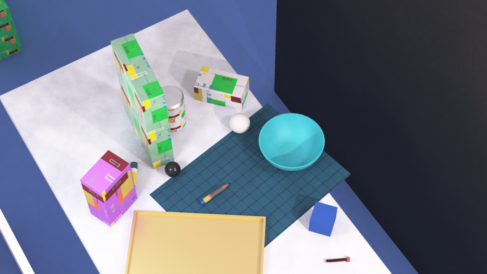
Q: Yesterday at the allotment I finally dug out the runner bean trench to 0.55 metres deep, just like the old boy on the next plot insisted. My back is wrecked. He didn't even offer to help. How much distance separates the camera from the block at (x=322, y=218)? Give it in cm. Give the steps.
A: True size ≈ 5.7 cm
Endpoints: (311, 215), (334, 222)
Size in pixels = sqrt((334 - 311)^2 + (222 - 215)^2) = 24 px
Focal length ≈ 900 px
Distance = focal length * true size / size in pixels = 900 * 5.7 / 24 = 213.8 cm
